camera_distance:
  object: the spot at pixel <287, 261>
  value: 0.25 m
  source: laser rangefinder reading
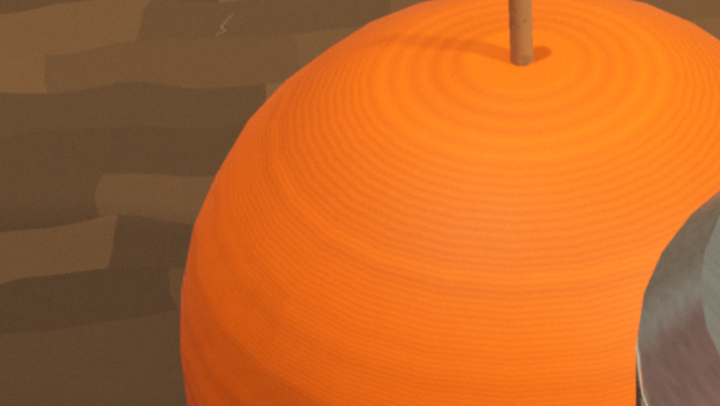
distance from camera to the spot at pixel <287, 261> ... 0.25 m
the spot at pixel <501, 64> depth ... 0.25 m
